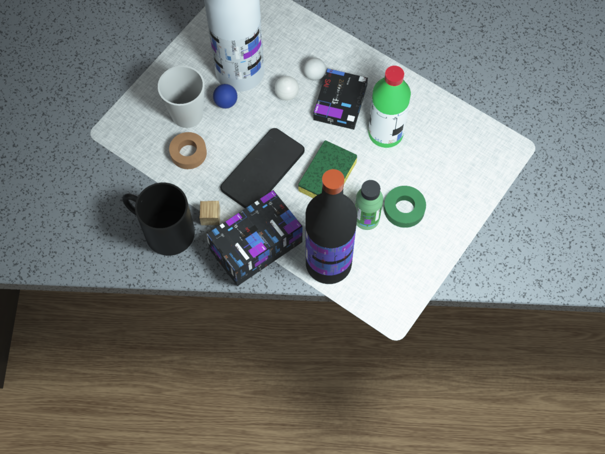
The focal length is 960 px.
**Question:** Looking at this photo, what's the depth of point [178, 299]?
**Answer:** approximately 2.26 m

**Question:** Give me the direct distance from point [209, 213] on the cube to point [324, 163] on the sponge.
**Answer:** approximately 0.21 m

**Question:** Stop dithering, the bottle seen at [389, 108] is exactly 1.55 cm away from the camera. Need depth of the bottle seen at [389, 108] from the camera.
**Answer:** That 1.55 cm doesn't fit this picture. I'd estimate 1.55 m.

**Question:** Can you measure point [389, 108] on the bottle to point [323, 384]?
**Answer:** approximately 0.84 m

